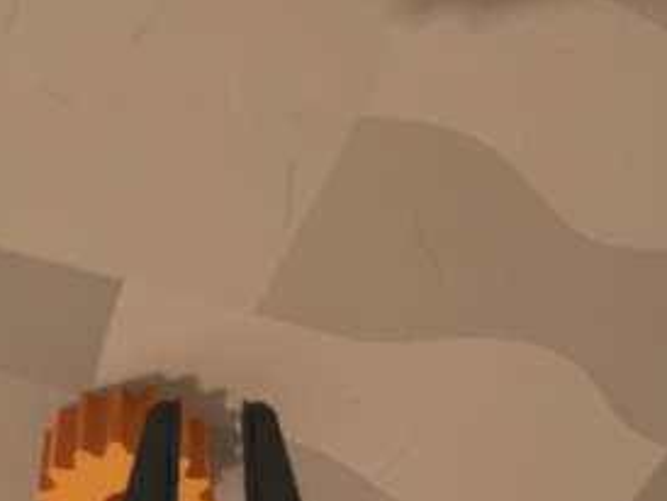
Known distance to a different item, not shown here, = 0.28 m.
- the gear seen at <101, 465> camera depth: 0.229 m
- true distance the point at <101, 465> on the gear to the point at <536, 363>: 0.099 m
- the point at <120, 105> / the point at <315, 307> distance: 0.063 m
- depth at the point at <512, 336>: 0.248 m
